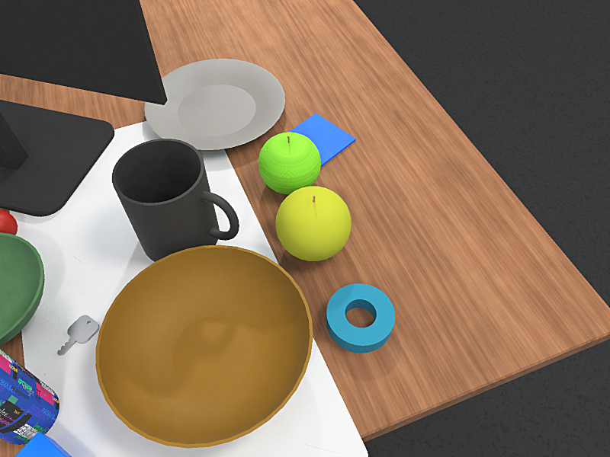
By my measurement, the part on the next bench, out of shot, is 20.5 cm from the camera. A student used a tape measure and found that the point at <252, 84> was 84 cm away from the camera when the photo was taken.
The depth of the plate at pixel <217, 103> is 81.9 cm.
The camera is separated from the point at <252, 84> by 84 cm.
